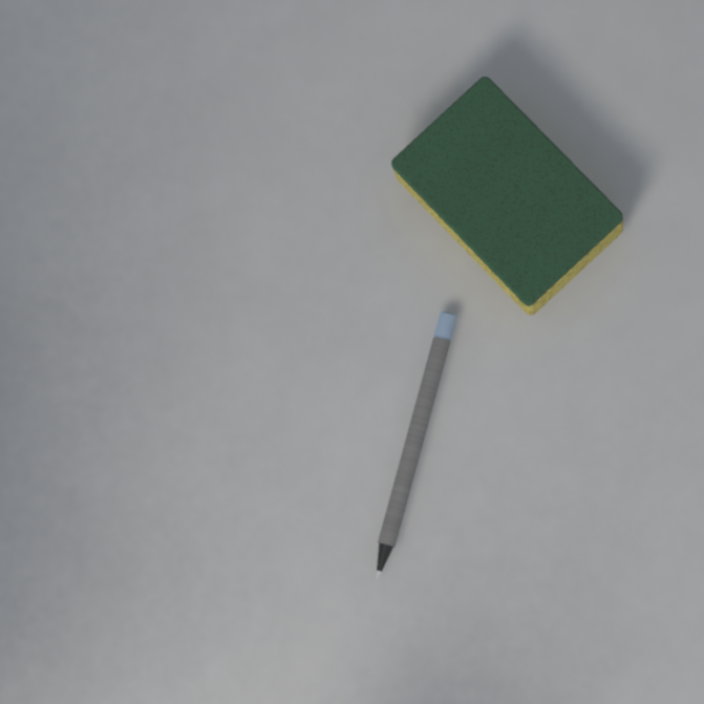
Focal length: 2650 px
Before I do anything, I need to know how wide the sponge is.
Around 0.06 m.
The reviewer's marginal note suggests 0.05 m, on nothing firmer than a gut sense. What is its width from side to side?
Around 0.06 m.
